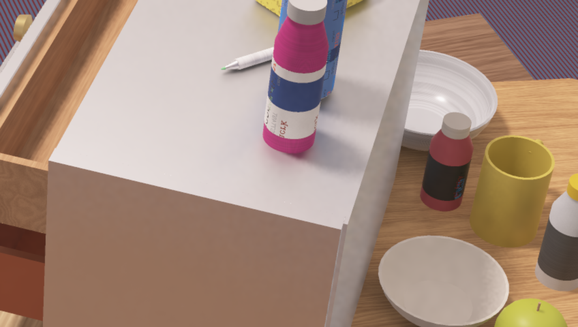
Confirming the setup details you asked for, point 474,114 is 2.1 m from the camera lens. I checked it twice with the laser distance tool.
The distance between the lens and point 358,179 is 1.48 m.
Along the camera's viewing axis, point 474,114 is 2.1 m out.
